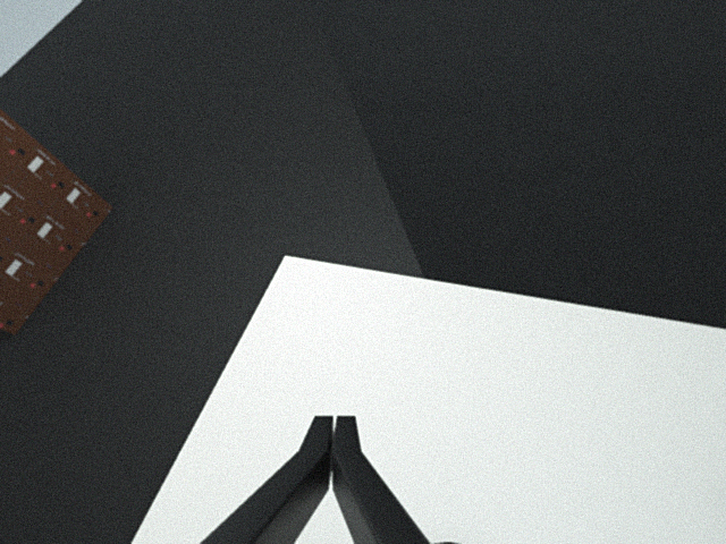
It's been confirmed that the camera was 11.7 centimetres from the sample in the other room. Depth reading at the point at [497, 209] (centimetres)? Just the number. 69.4
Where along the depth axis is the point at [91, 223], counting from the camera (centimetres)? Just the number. 205.4
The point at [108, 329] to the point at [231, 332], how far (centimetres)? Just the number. 54.4
